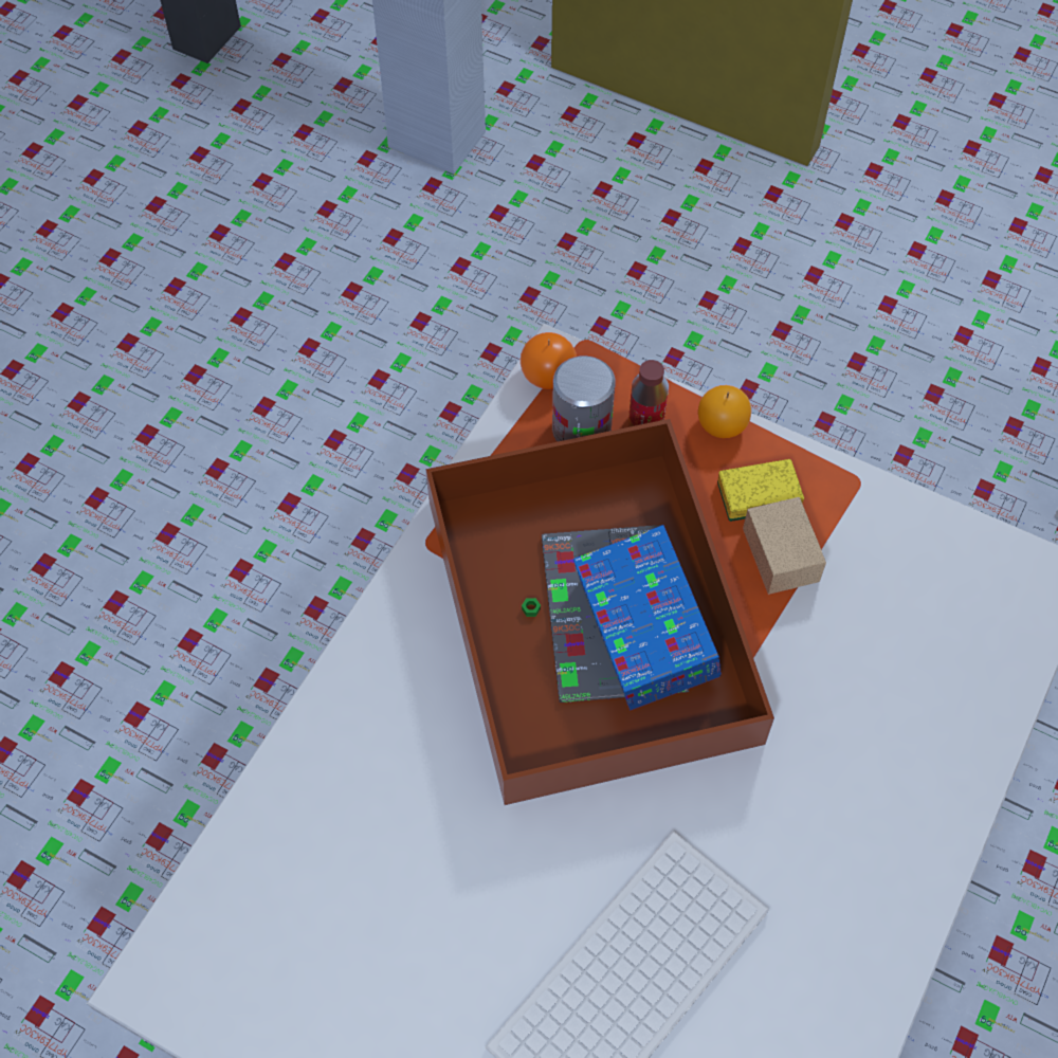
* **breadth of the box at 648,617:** 0.11 m
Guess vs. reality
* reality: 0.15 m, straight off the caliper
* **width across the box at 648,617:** 0.15 m
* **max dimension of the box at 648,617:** 0.24 m
